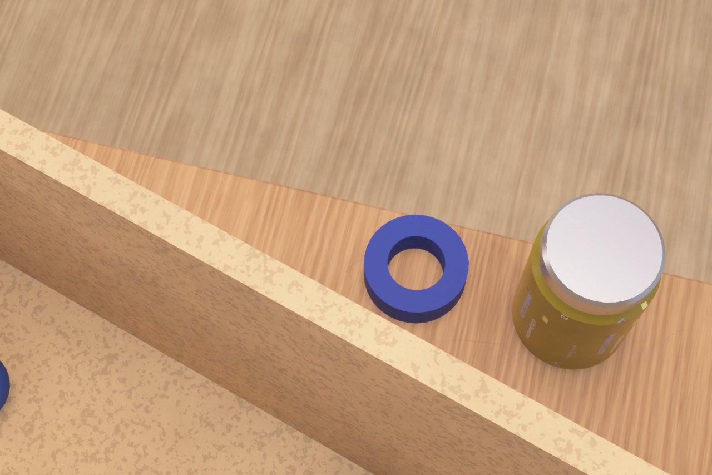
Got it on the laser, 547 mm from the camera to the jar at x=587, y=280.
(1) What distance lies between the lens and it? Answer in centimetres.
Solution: 54.7 cm
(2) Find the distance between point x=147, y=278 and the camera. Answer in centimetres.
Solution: 50.2 cm
